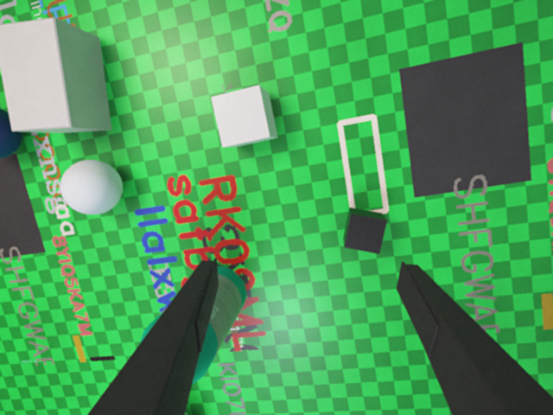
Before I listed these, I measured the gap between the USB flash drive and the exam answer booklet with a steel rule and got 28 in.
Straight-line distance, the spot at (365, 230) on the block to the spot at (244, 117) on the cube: 4.1 in.
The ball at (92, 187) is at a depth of 9 in.
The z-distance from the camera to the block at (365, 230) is 8.5 in.
